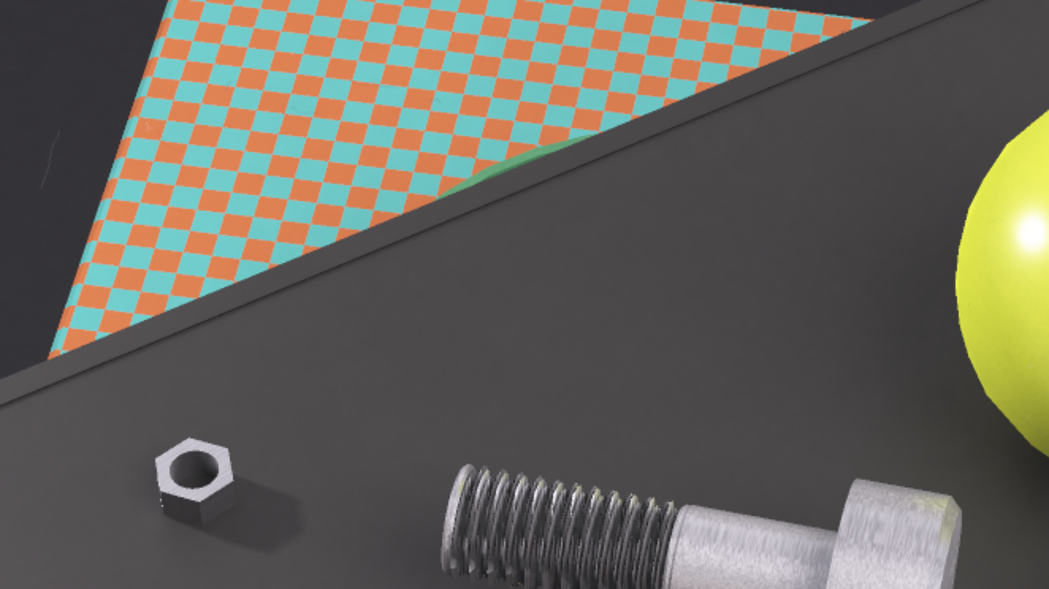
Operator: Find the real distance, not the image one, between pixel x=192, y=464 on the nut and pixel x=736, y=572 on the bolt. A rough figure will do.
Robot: 4in
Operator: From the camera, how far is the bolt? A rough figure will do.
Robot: 27in
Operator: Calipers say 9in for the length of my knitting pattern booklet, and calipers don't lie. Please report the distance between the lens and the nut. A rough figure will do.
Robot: 29in
